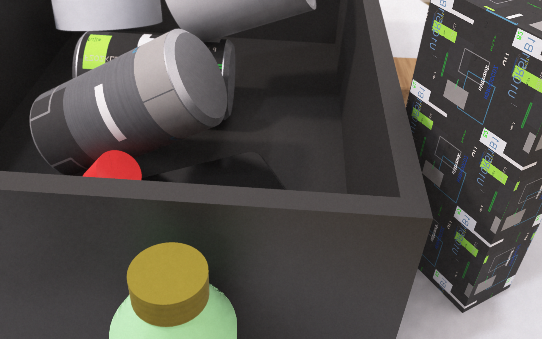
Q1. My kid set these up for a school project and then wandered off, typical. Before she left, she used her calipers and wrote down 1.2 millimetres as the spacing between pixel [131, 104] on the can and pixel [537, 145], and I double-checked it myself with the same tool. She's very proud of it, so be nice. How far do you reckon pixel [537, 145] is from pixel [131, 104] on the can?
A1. 1.2 millimetres can't be right. It looks like about 226 millimetres.

